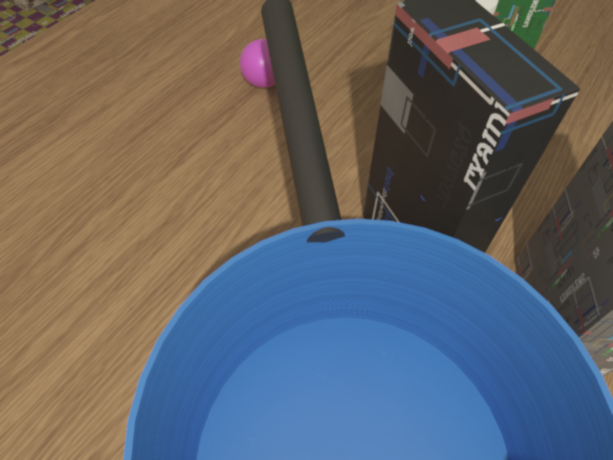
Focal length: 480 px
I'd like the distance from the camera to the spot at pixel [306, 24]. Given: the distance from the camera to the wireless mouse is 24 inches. Close to 22 inches.
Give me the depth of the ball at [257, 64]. It's about 18 inches away.
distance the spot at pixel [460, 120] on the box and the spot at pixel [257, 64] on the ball Somewhere around 11 inches.
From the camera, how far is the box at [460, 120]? The depth is 9 inches.
